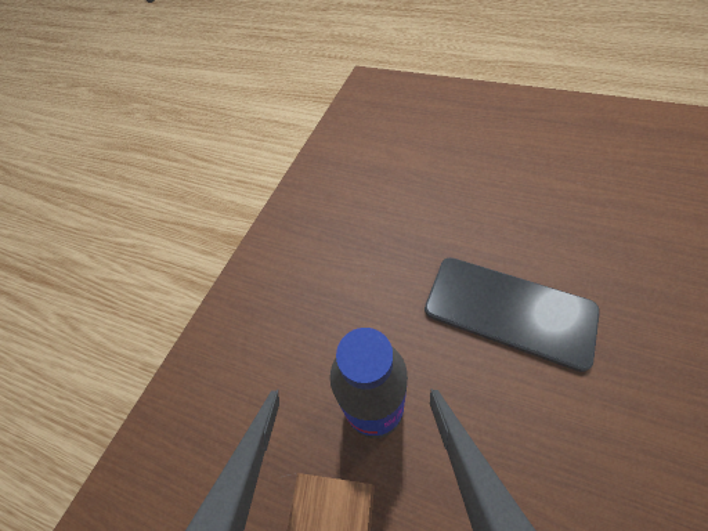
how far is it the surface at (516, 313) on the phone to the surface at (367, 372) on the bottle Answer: The distance is about 0.19 metres.
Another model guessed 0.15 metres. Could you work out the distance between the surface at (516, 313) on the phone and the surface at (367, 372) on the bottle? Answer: Estimated: 0.19 metres.
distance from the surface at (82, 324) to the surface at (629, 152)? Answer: ~1.37 metres
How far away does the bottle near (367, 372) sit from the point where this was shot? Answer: 0.19 metres, roughly.
